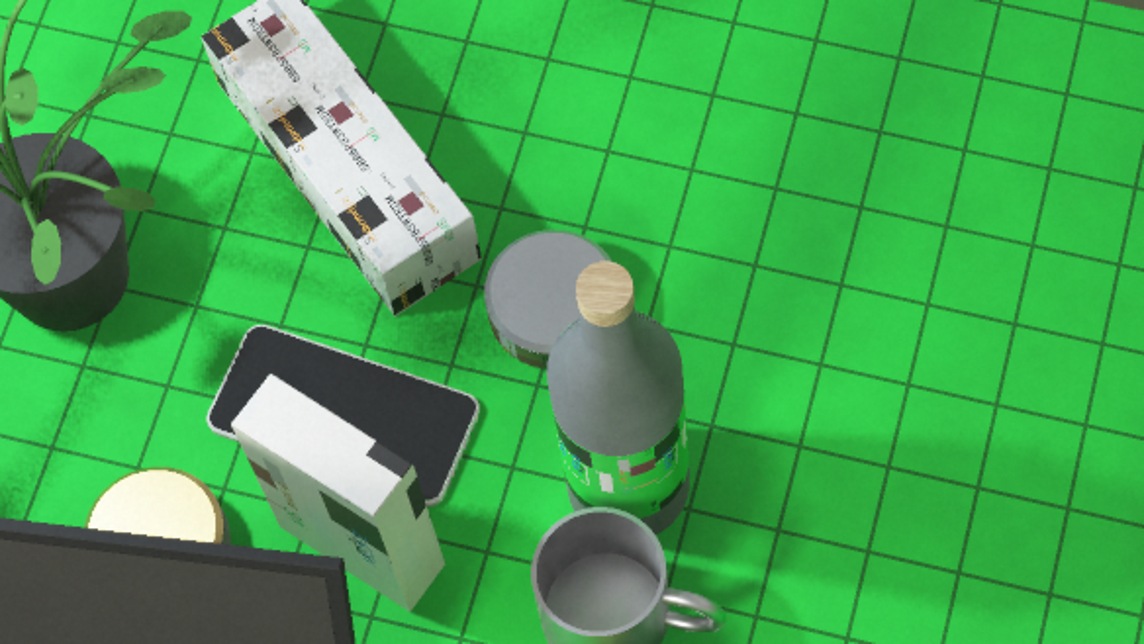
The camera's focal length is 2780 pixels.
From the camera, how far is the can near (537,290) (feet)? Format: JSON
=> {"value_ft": 5.7}
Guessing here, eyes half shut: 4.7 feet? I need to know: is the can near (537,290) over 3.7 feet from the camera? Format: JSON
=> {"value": true}
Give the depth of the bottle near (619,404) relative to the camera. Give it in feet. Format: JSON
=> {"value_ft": 5}
